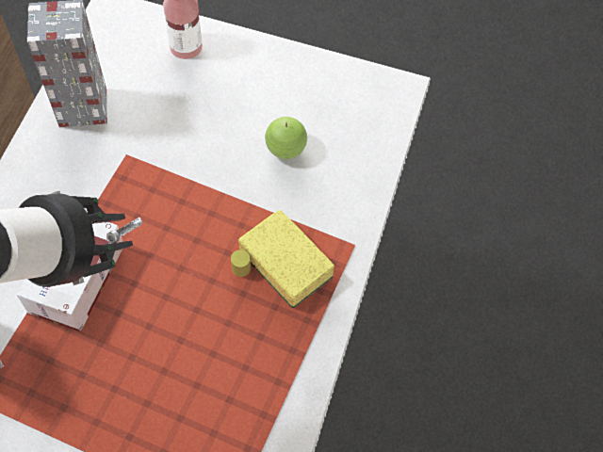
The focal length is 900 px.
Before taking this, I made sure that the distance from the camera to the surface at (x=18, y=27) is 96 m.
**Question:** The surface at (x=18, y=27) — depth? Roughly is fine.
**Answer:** About 96 in, going by the photo. Is 96 m a typo?

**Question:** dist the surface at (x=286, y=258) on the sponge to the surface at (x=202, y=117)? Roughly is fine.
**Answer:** approx 11 in

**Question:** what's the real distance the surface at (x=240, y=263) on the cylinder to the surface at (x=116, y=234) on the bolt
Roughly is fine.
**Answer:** Somewhere around 12 in.

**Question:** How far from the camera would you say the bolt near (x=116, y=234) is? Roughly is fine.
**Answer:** About 35 in from the camera.

